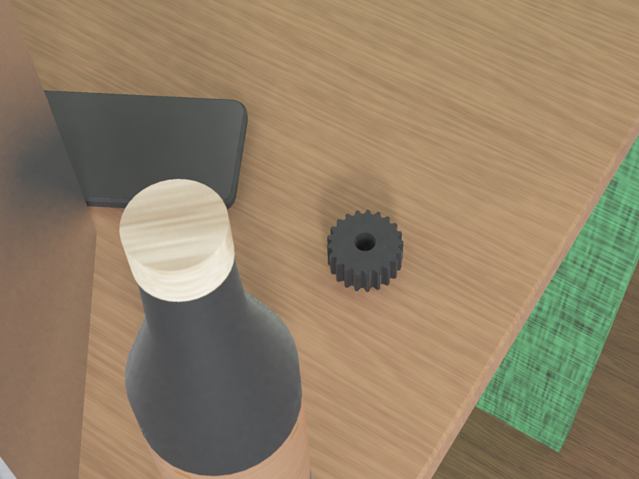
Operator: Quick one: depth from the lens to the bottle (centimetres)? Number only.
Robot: 33.6
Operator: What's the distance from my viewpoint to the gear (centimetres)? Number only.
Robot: 54.7
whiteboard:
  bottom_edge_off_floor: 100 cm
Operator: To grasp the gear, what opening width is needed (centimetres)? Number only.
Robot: 3.7
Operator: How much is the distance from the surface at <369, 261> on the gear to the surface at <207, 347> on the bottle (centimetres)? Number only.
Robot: 21.7
